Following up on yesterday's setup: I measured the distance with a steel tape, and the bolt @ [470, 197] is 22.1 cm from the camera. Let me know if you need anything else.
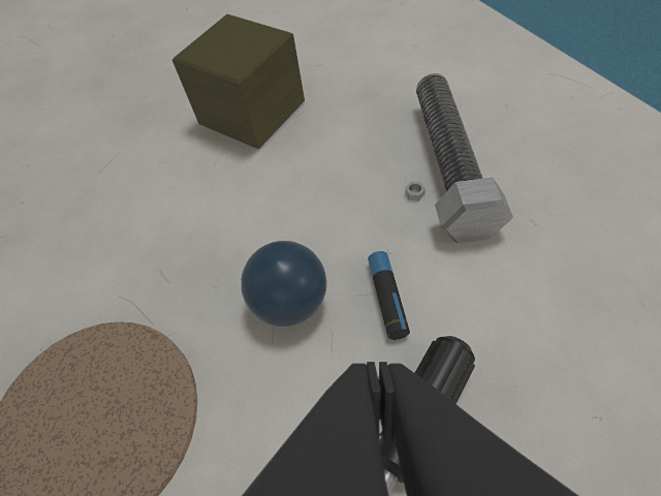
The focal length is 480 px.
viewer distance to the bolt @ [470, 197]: 22.1 cm
